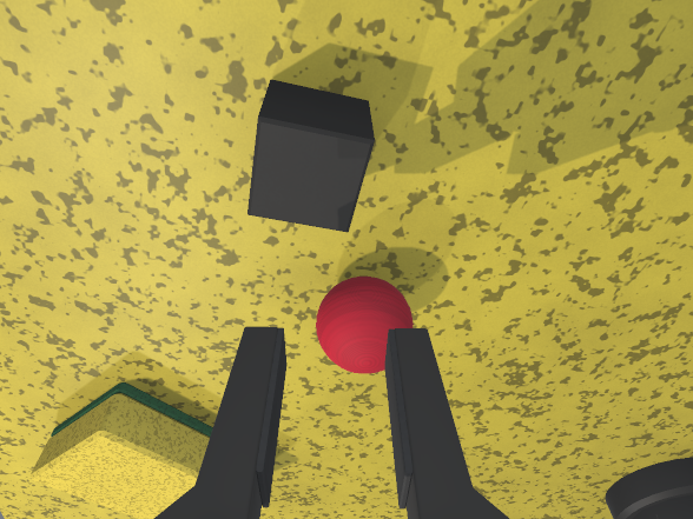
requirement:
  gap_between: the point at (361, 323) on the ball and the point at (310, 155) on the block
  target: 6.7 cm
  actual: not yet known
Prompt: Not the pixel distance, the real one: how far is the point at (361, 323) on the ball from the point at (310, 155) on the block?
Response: Approximately 6.9 cm

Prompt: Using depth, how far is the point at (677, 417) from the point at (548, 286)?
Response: Approximately 15.1 cm

